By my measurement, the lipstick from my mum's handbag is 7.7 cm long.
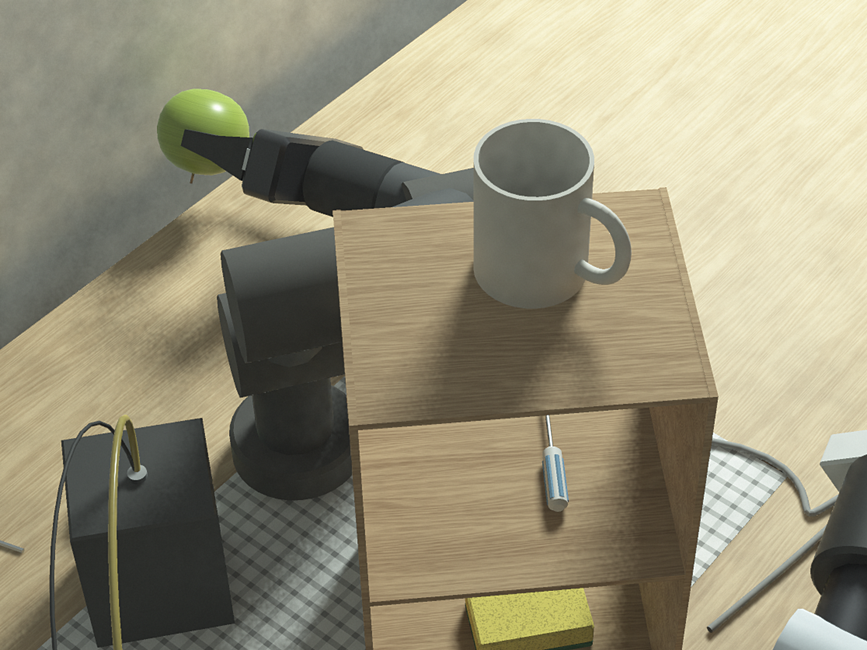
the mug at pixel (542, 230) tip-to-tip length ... 11.9 cm
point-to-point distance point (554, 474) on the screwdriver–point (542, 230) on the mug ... 24.2 cm
